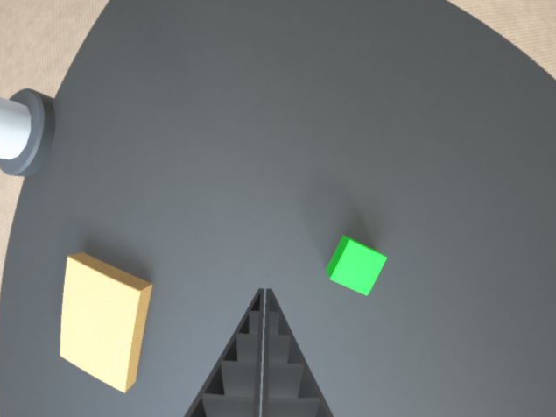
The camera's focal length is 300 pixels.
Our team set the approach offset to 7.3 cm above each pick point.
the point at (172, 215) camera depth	22.5 cm
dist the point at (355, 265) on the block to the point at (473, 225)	11.4 cm
